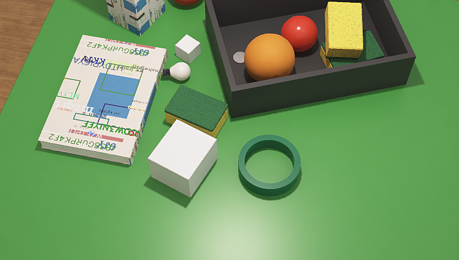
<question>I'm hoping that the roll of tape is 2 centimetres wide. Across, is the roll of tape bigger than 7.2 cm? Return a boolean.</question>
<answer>True</answer>
